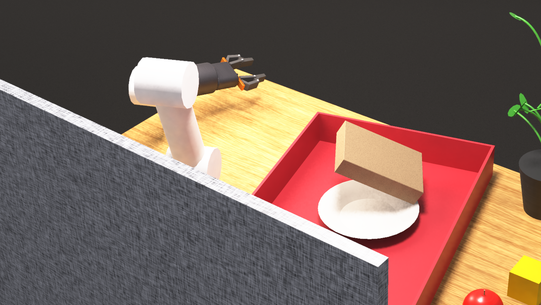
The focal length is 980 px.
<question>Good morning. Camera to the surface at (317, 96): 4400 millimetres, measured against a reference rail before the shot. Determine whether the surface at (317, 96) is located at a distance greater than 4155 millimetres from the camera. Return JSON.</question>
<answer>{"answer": true}</answer>
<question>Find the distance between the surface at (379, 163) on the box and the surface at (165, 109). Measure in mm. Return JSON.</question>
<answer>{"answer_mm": 508}</answer>
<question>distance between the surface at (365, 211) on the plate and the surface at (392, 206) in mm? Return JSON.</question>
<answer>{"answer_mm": 66}</answer>
